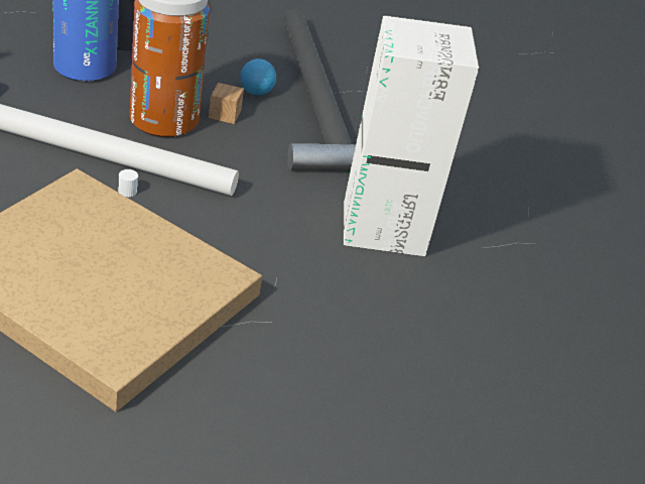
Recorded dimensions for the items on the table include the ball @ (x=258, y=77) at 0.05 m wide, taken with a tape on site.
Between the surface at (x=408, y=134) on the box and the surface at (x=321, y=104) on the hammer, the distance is 0.31 m.
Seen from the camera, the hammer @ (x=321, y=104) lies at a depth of 1.45 m.
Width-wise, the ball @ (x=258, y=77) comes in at 0.05 m.
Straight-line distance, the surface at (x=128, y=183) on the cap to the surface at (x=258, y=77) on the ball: 0.3 m.
